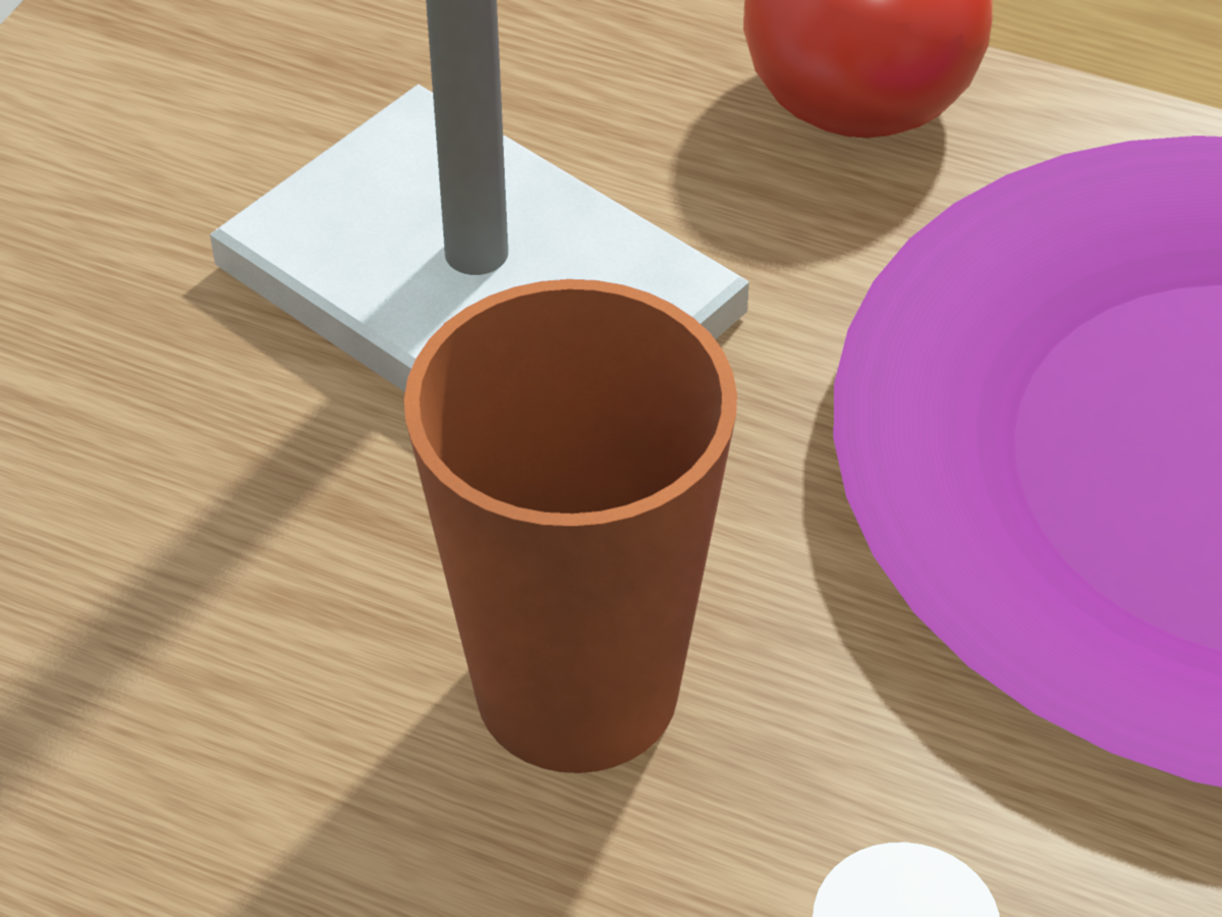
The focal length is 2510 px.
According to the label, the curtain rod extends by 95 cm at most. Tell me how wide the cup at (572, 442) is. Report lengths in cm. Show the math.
Depth ≈ 50.7 cm
Opposite edges: (440, 558), (721, 487)
Size in pixels = sqrt((721 - 440)^2 + (558 - 487)^2) = 290 px
Actual size = depth * size in pixels / focal length = 50.7 * 290 / 2510 = 5.9 cm
